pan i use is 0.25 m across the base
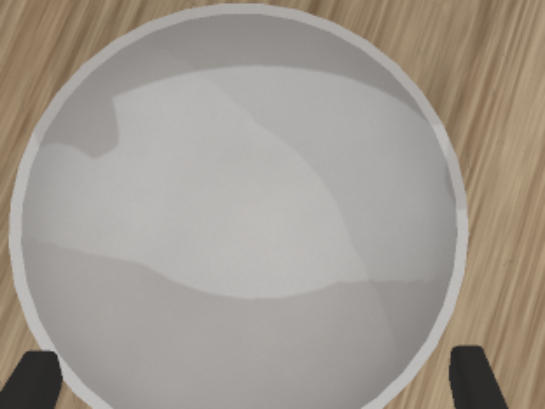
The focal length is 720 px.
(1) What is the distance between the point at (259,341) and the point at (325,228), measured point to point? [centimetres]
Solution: 3.9
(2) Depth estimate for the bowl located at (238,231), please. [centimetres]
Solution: 21.6
